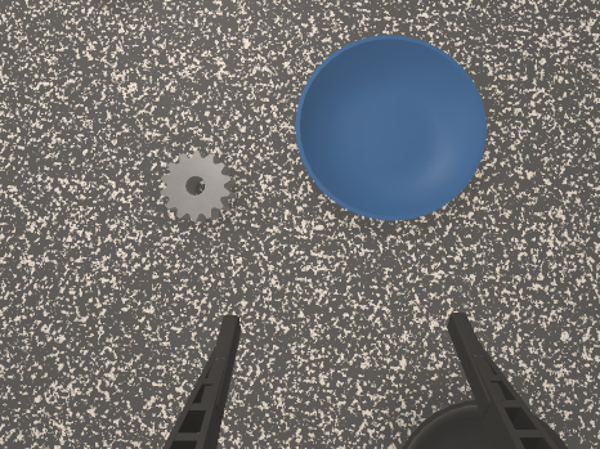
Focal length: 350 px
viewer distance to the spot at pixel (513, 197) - 0.258 metres
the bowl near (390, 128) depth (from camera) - 0.261 metres
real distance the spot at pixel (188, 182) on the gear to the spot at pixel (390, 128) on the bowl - 0.155 metres
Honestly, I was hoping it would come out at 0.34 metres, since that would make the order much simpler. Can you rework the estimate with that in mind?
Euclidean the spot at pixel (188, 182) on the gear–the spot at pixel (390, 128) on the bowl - 0.155 metres
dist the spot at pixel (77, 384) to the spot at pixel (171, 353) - 0.072 metres
